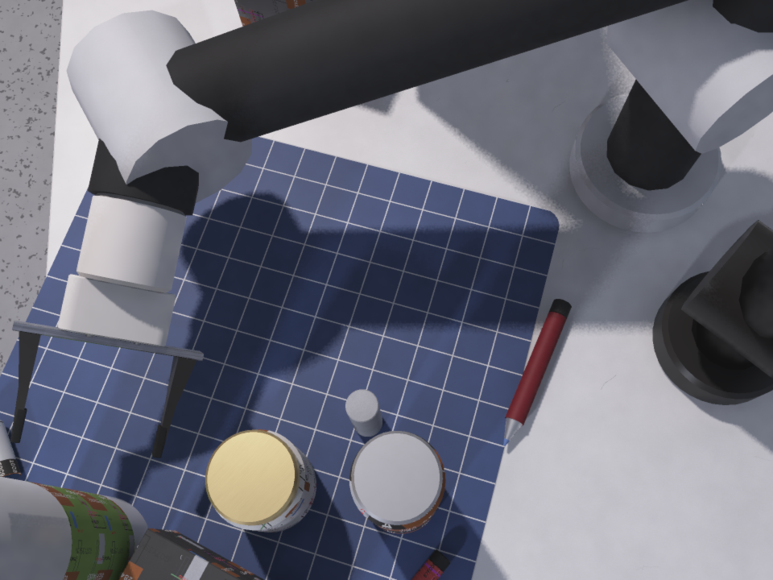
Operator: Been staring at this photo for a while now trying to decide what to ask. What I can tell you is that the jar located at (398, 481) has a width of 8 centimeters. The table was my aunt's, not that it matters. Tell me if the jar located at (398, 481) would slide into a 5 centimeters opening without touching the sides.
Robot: No
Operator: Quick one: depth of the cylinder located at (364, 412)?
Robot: ~76 centimeters
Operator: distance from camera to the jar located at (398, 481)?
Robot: ~64.8 centimeters
